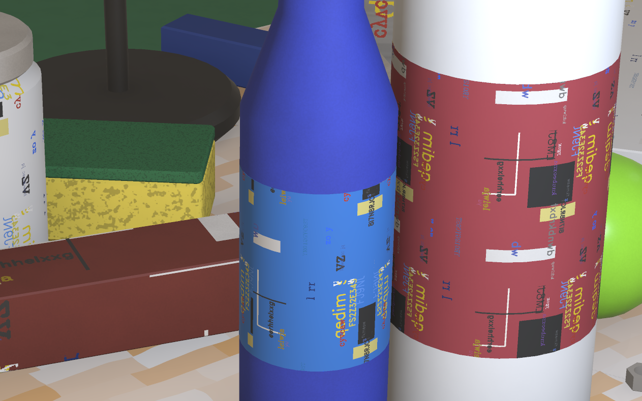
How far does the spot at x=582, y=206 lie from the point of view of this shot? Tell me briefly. Approximately 30.1 inches.
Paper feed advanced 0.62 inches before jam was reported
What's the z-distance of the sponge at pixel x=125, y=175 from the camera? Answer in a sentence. That's 36.9 inches.
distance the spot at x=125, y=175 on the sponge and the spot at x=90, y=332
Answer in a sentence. I'd say 4.4 inches.
